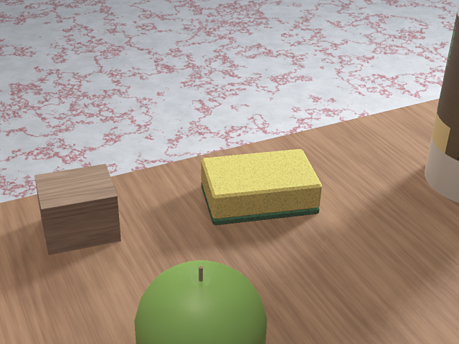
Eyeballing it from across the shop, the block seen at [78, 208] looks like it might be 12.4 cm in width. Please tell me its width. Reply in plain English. Something like 5.7 cm.
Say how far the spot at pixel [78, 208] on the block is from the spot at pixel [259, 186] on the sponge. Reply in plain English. It comes to 14.7 cm.
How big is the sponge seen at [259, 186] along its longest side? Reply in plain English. About 9.9 cm, I think.
